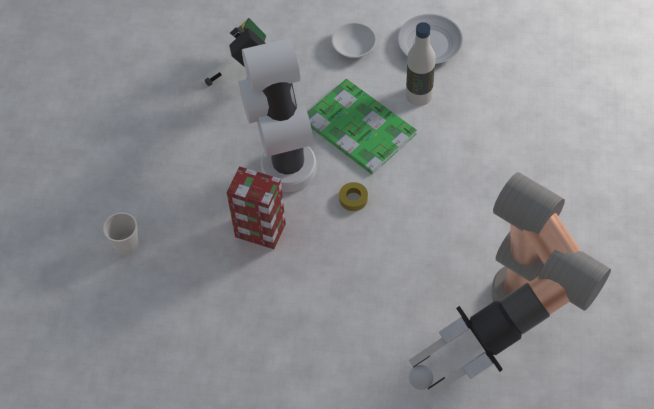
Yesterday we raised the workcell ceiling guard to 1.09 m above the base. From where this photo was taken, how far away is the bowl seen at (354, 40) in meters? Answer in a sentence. Relative to the camera, the bowl seen at (354, 40) sits at a depth of 2.71 m.
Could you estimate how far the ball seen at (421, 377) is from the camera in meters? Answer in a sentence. In camera coordinates, the ball seen at (421, 377) has a depth of 1.99 m.
